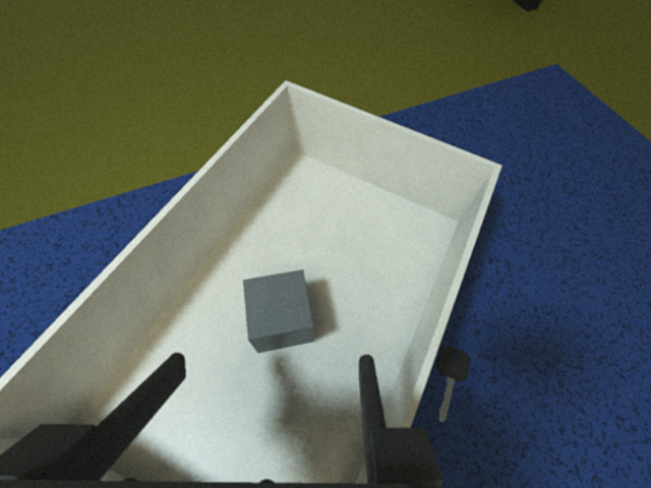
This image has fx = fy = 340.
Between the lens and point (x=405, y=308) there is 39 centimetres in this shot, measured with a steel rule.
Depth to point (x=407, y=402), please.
25 centimetres
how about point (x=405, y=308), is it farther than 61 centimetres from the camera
no
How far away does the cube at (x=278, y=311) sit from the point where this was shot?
32 centimetres
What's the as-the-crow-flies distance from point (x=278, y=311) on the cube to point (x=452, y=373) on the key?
20 centimetres
